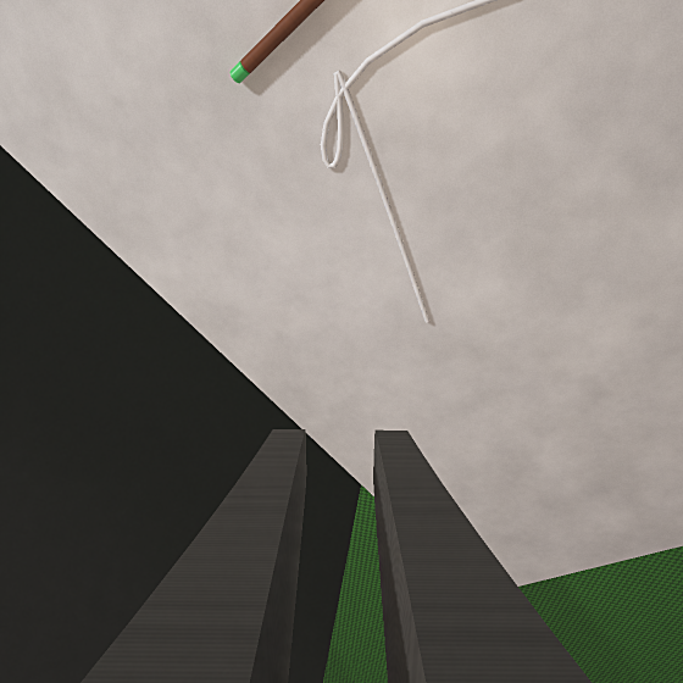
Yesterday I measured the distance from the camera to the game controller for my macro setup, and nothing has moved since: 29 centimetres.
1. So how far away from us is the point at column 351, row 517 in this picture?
Approx. 91.5 centimetres.
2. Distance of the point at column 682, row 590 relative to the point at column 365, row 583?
Approx. 114.3 centimetres.
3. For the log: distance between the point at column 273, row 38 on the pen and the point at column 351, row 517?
Approx. 80.2 centimetres.
